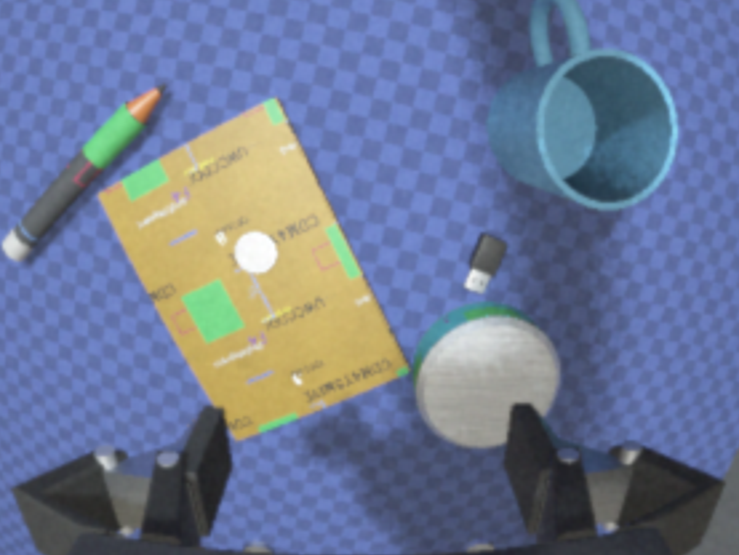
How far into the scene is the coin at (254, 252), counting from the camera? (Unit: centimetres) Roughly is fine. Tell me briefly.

Depth: 29 centimeters.

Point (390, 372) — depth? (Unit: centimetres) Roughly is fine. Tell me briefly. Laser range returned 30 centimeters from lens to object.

30 centimeters.

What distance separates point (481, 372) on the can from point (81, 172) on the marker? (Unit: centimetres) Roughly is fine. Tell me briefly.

24 centimeters

